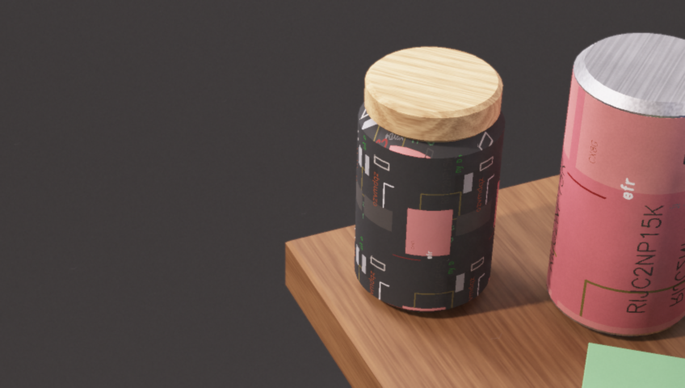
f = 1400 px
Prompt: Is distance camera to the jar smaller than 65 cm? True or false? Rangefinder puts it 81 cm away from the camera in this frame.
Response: False

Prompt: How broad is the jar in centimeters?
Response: 8.5 cm

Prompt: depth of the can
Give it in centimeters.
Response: 79.6 cm

